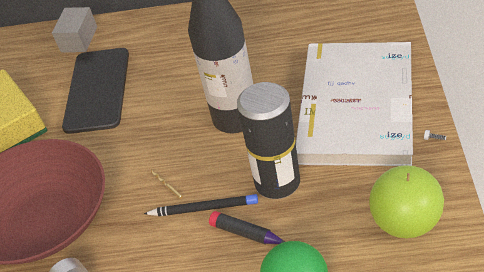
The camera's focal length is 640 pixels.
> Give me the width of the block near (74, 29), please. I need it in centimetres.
roughly 6.2 cm
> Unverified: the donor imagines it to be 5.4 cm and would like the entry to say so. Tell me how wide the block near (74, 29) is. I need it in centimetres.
roughly 6.2 cm
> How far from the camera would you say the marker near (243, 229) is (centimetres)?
roughly 68.2 cm
